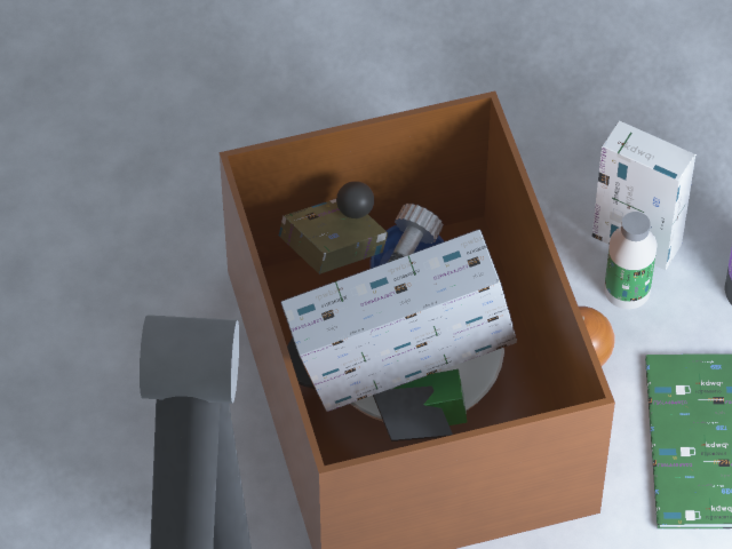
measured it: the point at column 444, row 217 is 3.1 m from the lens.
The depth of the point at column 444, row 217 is 3.1 m.
